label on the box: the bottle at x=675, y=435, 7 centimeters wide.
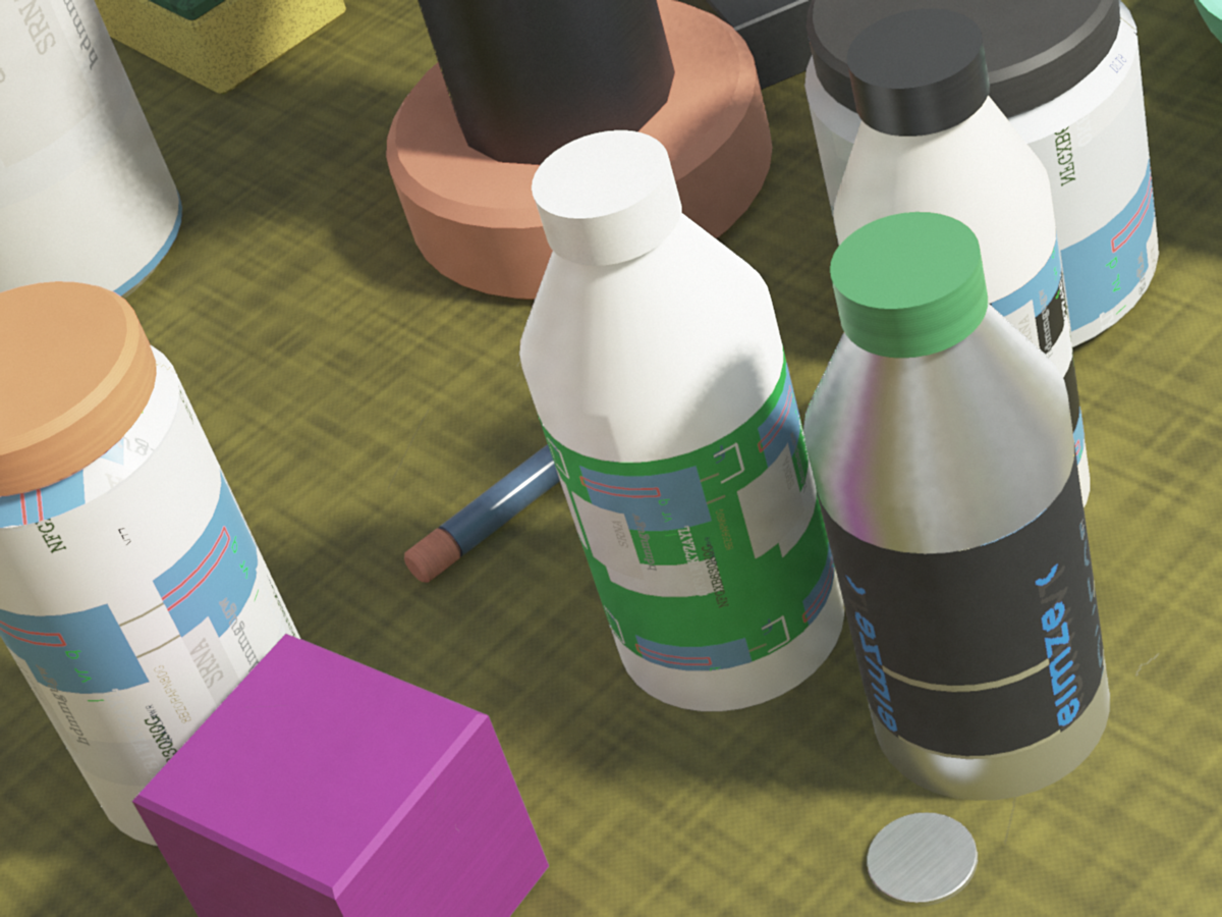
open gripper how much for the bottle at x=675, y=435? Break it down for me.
Real size = 7.0 cm, as given
There's nothing to calculate: the width is 7.0 cm.
